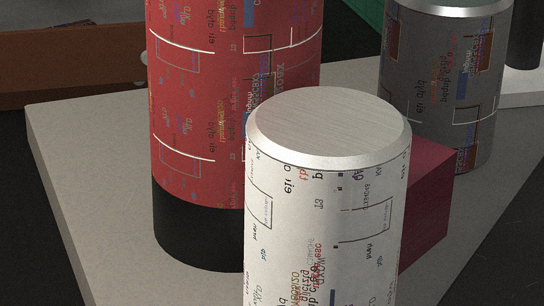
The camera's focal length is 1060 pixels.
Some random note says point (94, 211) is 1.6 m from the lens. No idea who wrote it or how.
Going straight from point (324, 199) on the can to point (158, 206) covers 0.14 m.
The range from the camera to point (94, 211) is 0.599 m.
